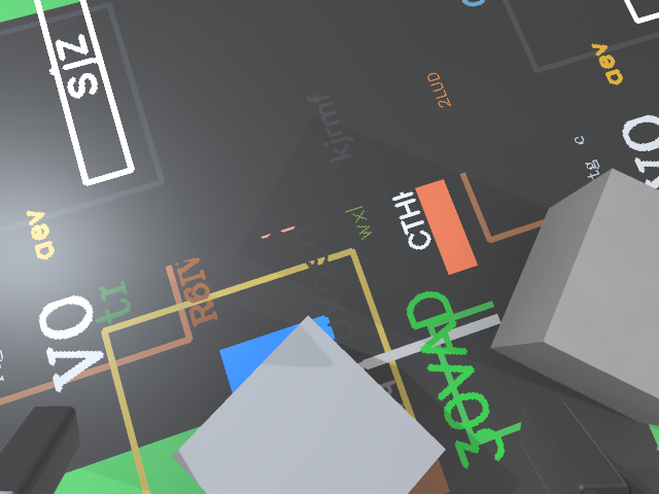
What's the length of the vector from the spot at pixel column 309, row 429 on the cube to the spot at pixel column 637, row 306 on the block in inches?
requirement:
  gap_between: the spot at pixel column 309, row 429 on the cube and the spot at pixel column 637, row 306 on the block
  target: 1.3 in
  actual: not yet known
about 4.3 in
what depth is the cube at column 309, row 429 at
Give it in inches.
about 6.3 in
